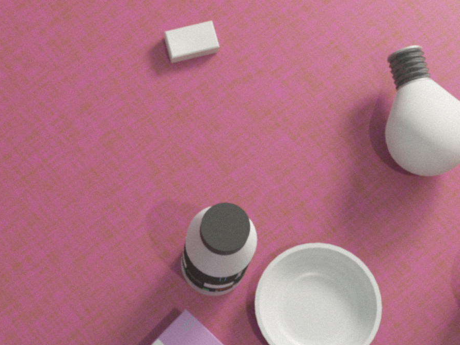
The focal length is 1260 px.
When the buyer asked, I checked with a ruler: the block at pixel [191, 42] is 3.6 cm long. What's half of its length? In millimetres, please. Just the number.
18

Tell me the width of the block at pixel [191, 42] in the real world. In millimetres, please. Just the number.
23

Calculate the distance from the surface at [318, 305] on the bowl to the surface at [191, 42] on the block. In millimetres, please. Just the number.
208

